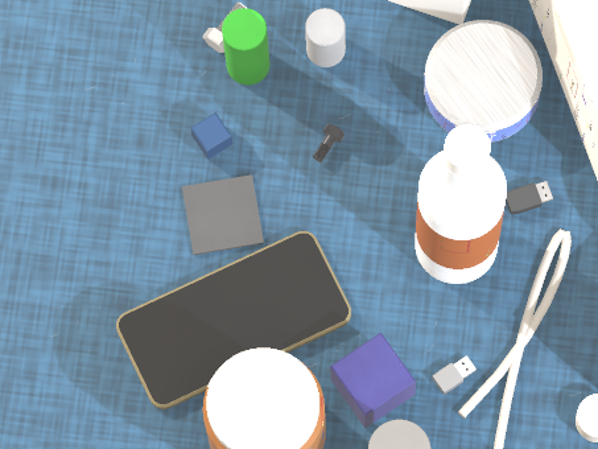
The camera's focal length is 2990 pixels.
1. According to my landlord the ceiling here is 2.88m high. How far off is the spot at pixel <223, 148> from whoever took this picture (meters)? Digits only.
2.18
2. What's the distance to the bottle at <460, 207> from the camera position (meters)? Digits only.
2
